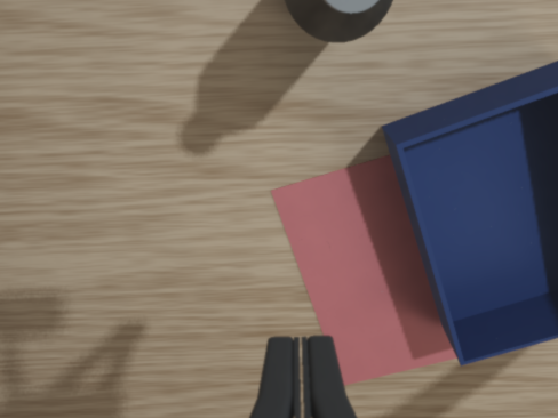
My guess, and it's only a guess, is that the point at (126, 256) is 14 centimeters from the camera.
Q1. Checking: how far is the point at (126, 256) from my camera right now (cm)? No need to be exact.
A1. 47 centimeters

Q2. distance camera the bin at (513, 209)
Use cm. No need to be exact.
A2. 43 centimeters

